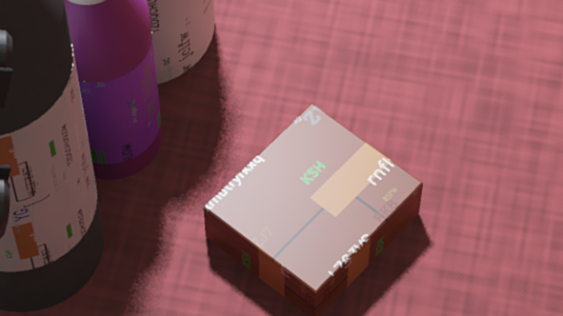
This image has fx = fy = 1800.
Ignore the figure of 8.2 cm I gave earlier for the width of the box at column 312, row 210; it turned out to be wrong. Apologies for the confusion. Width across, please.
The physical width of the box at column 312, row 210 comes out to 8.3 cm.
